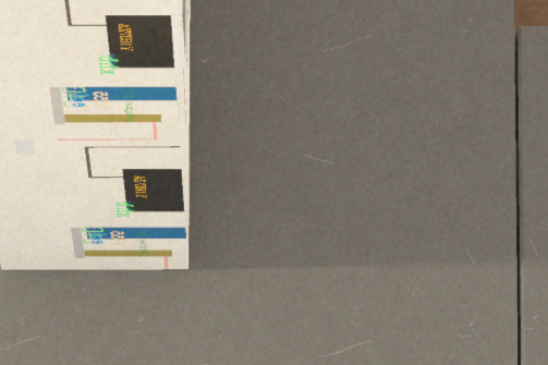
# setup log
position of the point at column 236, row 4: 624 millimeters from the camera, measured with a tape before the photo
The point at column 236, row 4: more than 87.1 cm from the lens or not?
no

